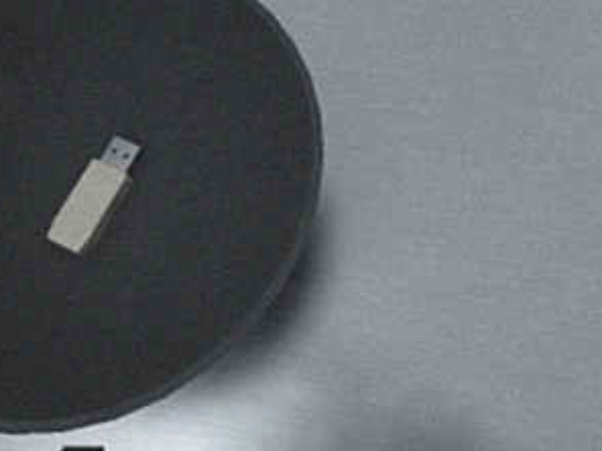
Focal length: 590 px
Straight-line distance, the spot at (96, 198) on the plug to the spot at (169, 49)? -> 6.3 centimetres
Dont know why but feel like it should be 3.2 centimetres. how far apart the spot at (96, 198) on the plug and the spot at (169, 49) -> 6.3 centimetres
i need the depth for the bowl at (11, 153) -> 22.5 centimetres
